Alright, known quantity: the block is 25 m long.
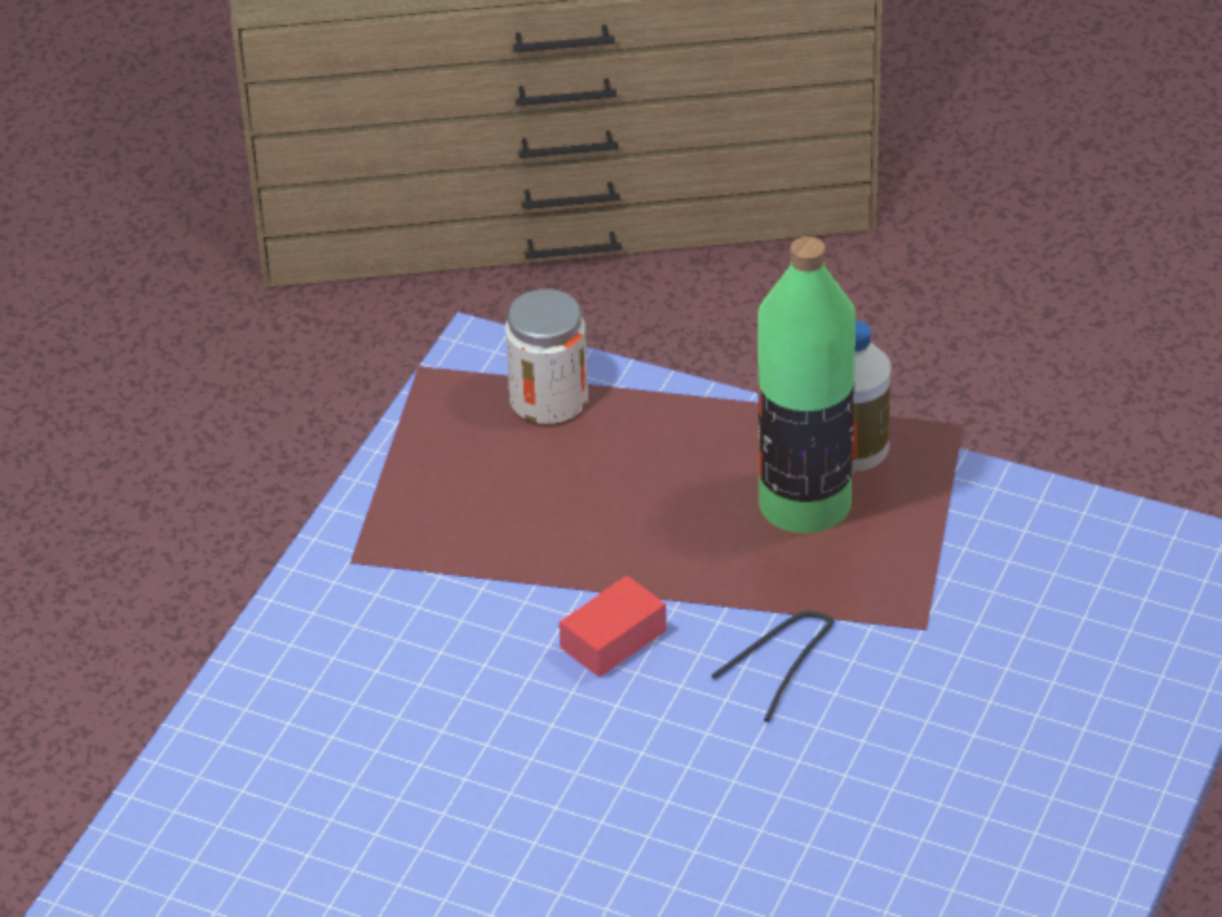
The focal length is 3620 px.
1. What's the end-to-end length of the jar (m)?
about 0.13 m
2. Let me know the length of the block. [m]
It looks closer to 0.09 m, so I'd double-check that 25 m.
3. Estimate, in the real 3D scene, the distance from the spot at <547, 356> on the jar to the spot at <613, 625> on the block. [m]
about 0.32 m
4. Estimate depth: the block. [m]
about 3.27 m
